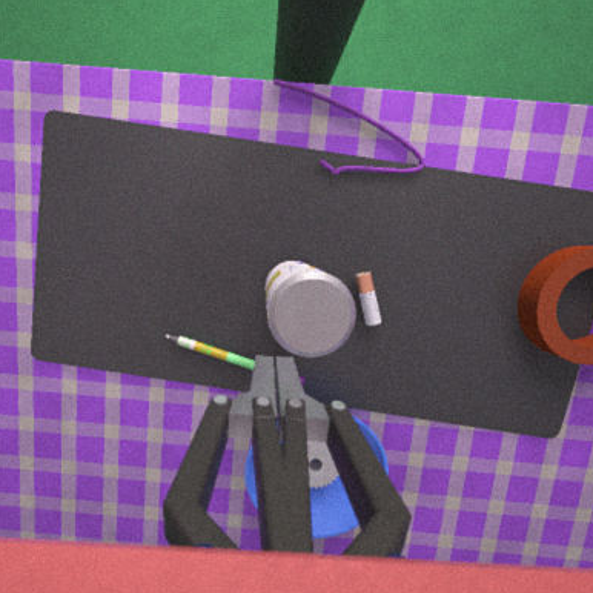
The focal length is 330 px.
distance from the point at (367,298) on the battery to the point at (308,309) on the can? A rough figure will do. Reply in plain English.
A string stretched from the point at (367,298) on the battery to the point at (308,309) on the can would measure 14 cm.

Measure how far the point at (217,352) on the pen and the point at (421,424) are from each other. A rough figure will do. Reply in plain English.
The Euclidean distance from the point at (217,352) on the pen to the point at (421,424) measures 23 cm.

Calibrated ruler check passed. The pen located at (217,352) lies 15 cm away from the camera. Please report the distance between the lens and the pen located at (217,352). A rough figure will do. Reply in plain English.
In camera coordinates, the pen located at (217,352) has a depth of 15 cm.

